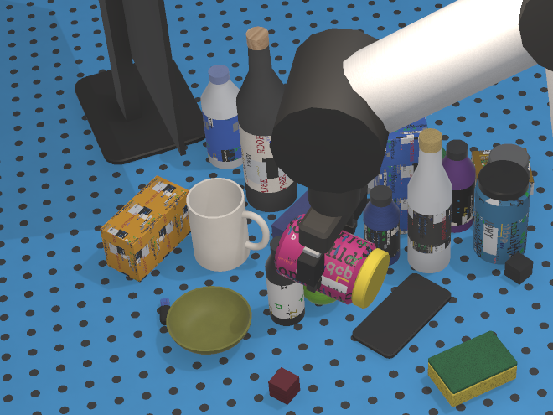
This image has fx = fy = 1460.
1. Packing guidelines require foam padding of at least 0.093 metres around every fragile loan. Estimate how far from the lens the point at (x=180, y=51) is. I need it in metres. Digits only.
2.42
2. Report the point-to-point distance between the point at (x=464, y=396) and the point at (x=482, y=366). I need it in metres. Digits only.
0.04
